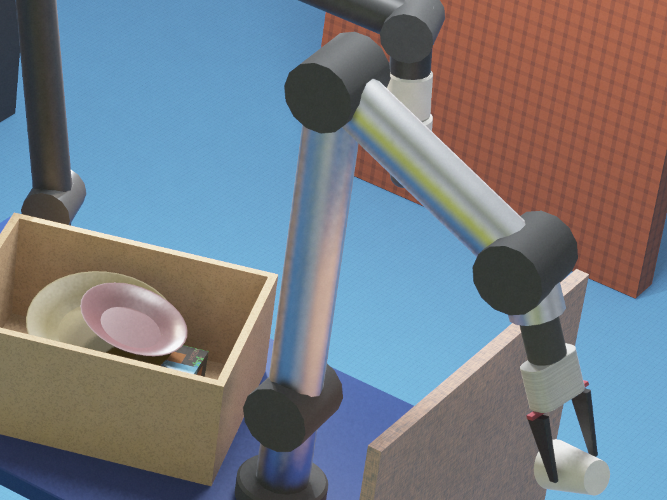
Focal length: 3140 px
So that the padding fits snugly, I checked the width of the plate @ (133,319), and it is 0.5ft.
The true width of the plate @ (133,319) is 0.5ft.
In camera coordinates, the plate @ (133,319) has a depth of 14.2ft.
